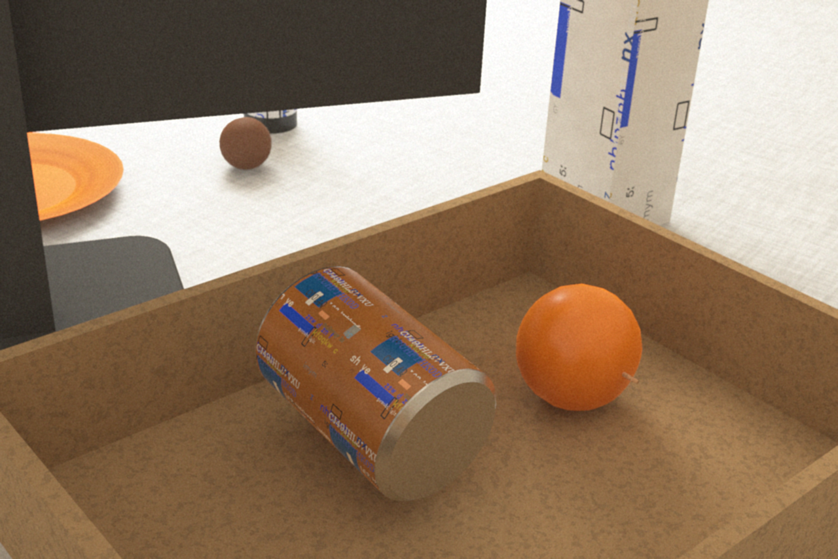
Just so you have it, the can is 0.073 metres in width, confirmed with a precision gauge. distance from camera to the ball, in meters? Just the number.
0.891
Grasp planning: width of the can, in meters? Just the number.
0.073
